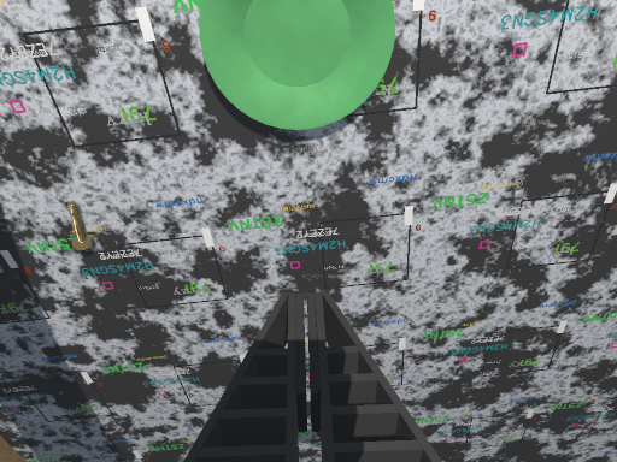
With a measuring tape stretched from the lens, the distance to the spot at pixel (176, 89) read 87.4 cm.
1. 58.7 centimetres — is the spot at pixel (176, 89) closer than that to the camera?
nope
